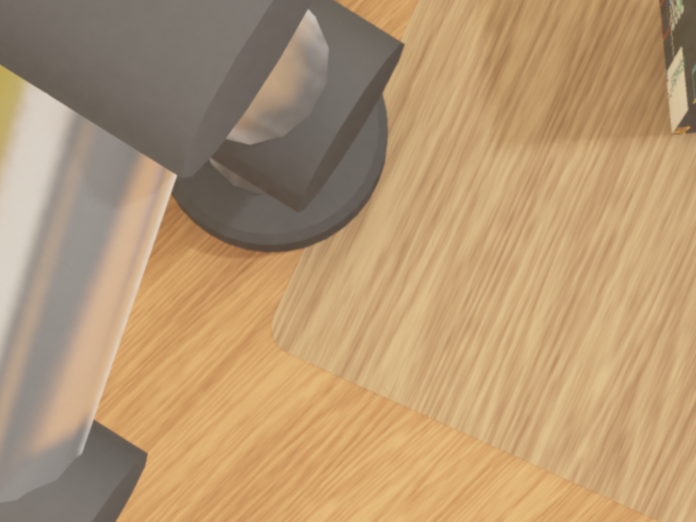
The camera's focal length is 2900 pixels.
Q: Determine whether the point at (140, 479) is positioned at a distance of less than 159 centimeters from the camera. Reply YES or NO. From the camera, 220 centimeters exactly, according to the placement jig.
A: NO
